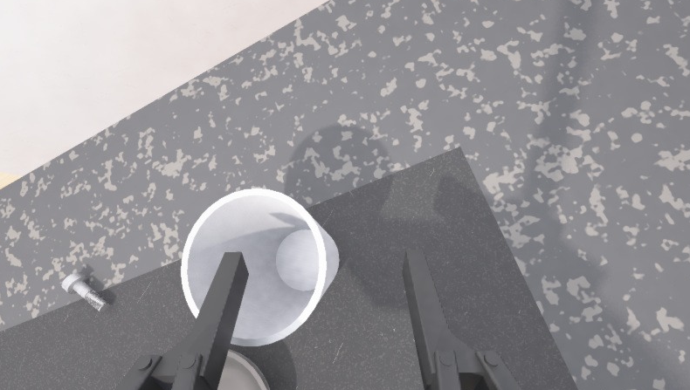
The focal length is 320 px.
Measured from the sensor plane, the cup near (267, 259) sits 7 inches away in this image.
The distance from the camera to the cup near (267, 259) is 7 inches.
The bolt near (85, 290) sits 8 inches from the camera.
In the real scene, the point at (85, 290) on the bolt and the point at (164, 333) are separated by 2 inches, point to point.
